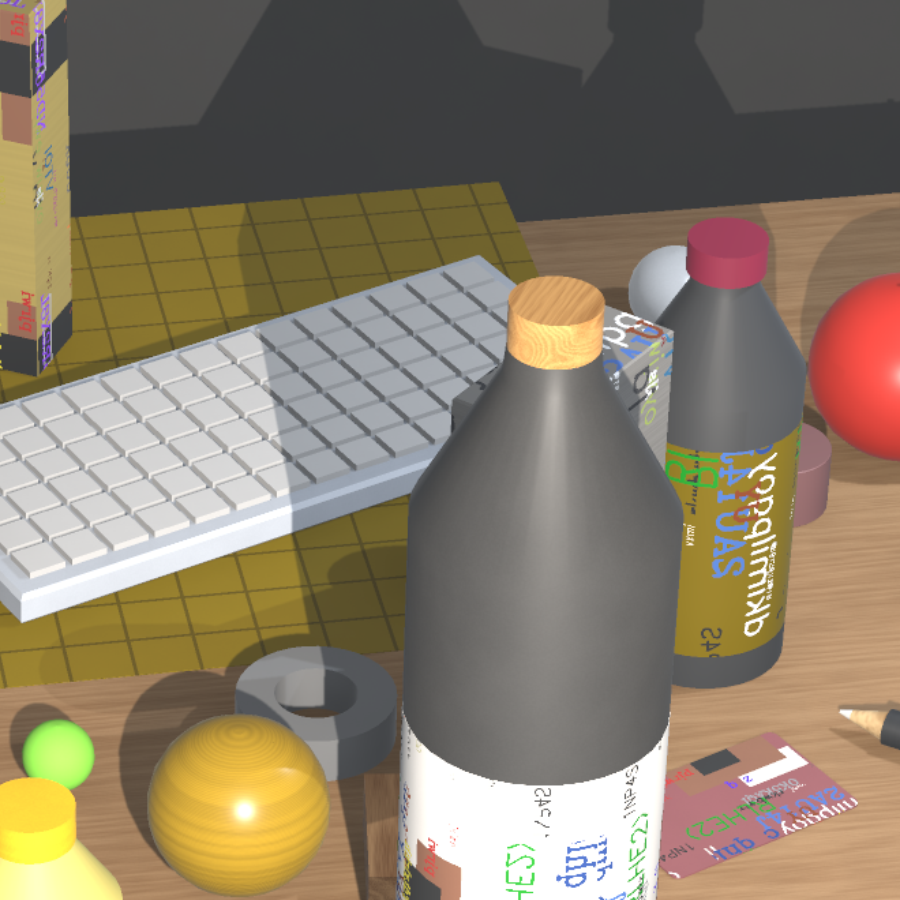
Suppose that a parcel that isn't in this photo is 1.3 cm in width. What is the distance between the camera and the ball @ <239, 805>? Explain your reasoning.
Real size ~ 6.5 cm
Edges: (147, 805), (329, 805)
Size in the image = 329 - 147 = 182 px
Focal length ~ 4710 px
Distance from the camera = focal length * real size / size in the image = 4710 * 6.5 / 182 = 168.2 cm
